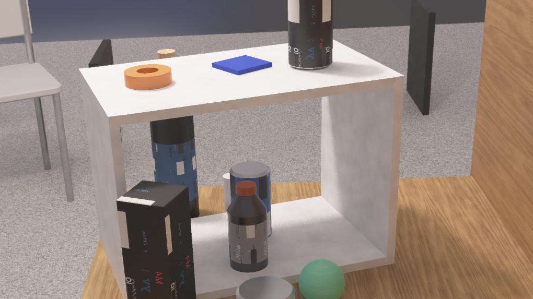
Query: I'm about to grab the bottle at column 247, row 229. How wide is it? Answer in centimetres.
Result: About 5.9cm
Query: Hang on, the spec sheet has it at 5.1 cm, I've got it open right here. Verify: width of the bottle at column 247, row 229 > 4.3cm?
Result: Yes
